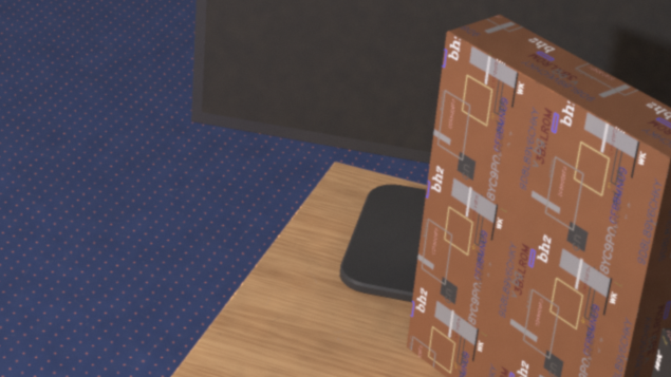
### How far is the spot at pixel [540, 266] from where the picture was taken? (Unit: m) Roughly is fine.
1.3

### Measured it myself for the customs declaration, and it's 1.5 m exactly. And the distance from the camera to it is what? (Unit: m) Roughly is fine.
1.5

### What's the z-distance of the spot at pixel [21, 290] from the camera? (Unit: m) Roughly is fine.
3

